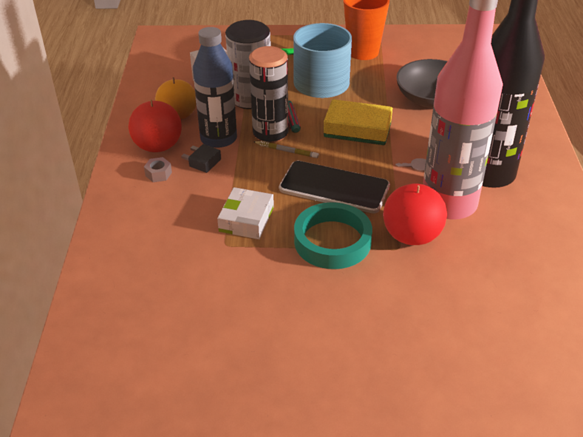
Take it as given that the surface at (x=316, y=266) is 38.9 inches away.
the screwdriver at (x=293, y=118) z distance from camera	47.5 inches
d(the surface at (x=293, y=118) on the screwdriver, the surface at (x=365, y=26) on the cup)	9.2 inches
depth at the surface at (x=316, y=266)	38.9 inches
